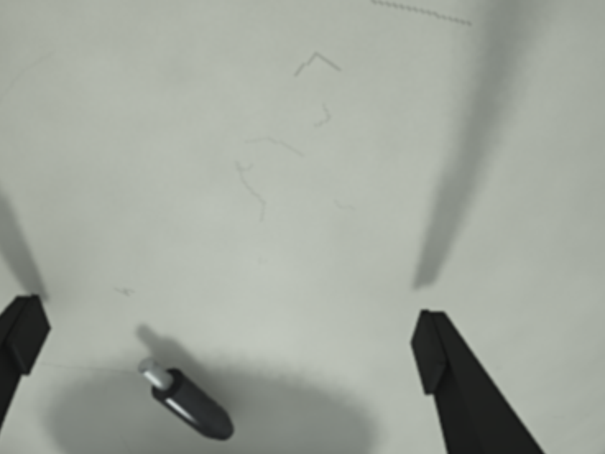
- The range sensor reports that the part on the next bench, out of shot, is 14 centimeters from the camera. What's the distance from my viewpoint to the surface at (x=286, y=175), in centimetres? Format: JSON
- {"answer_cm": 9.6}
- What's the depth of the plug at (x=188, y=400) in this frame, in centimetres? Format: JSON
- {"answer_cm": 12.6}
